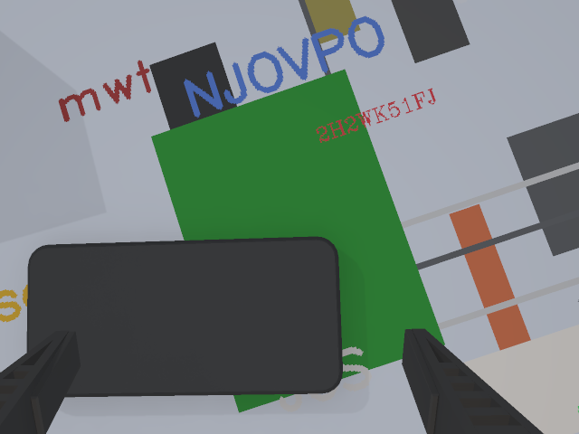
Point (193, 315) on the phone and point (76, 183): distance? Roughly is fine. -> 0.09 m
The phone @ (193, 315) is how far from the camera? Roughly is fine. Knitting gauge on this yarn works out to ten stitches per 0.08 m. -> 0.28 m
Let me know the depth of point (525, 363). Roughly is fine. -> 0.28 m
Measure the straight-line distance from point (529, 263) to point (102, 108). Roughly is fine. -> 0.23 m
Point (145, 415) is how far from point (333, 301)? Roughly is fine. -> 0.11 m
